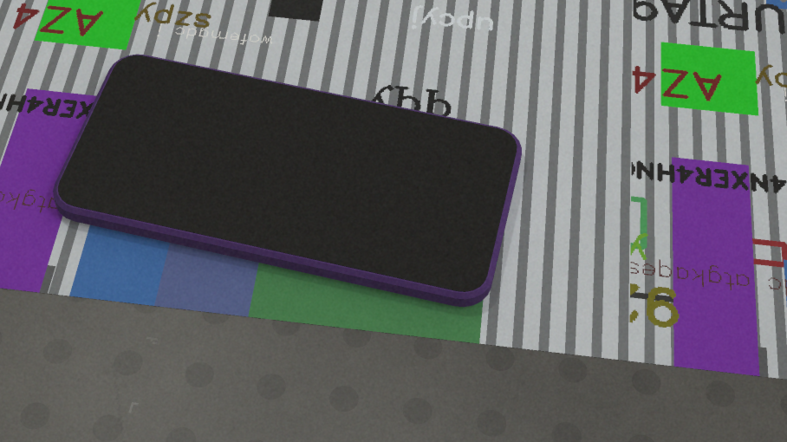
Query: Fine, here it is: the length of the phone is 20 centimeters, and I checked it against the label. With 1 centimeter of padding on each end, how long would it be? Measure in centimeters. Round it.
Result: 22 centimeters
